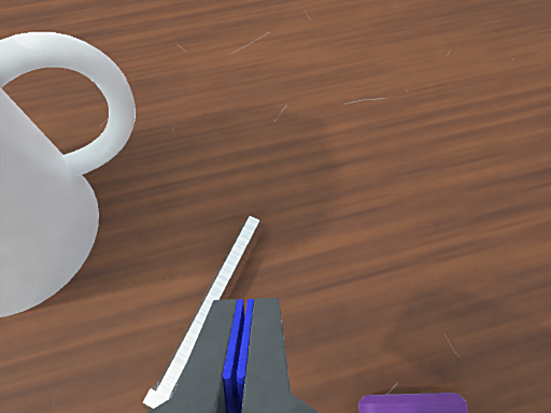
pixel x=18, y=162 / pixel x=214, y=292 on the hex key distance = 0.081 m
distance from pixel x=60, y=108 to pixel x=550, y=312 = 0.252 m
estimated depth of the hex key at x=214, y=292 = 0.152 m
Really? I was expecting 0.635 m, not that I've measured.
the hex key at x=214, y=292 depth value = 0.152 m
